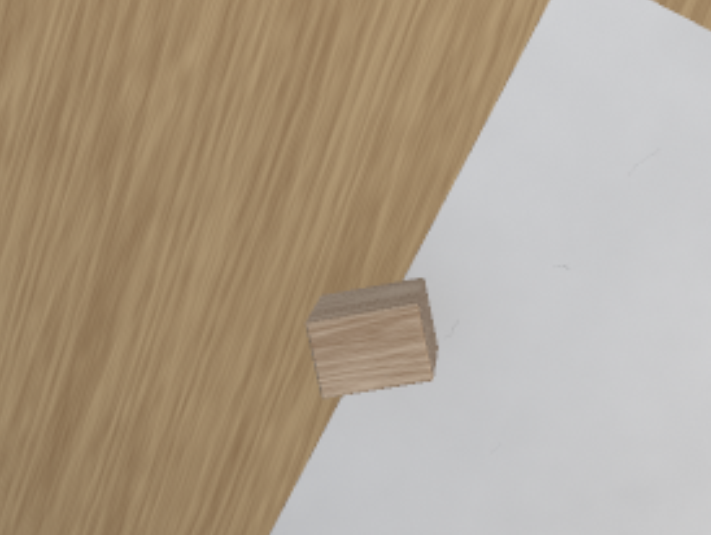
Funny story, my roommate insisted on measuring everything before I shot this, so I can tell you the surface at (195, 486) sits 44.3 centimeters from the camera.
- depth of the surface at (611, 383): 41.5 centimeters.
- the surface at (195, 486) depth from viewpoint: 44.3 centimeters.
